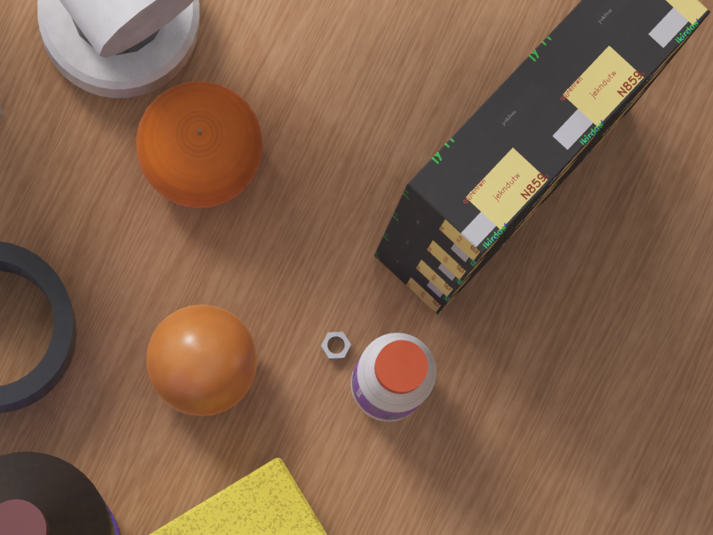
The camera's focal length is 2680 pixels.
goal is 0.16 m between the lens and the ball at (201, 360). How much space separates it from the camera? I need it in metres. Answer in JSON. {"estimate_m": 1.57}
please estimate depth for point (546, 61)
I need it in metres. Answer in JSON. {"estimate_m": 1.41}
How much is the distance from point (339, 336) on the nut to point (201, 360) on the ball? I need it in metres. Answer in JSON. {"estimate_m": 0.1}
